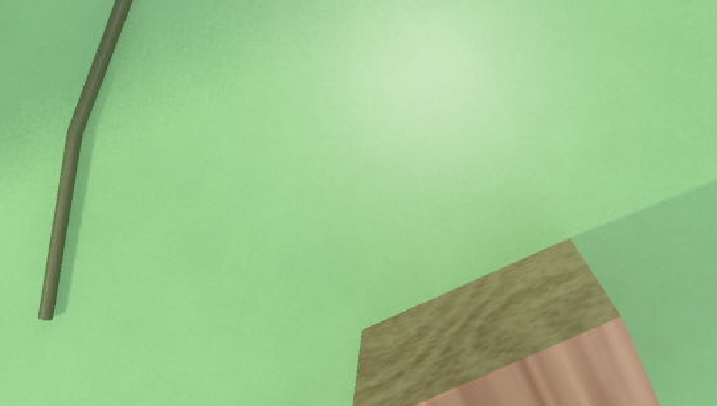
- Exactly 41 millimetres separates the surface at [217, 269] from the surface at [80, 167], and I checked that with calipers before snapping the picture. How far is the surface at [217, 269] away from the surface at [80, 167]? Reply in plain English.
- The segment joining the surface at [217, 269] and the surface at [80, 167] has a length of 41 millimetres.
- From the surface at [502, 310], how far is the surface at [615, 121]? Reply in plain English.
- Measured in 3D, the distance from the surface at [502, 310] to the surface at [615, 121] is 55 millimetres.
